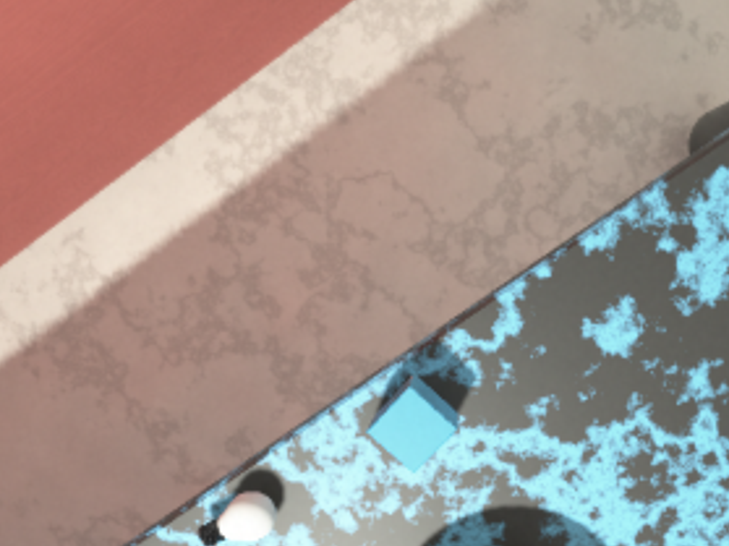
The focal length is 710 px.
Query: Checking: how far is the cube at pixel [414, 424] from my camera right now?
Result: About 32.1 centimetres.
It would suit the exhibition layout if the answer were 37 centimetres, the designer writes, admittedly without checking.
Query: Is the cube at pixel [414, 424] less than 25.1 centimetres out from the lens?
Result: No.
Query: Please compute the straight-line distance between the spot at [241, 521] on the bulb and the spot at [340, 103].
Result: About 73.8 centimetres.
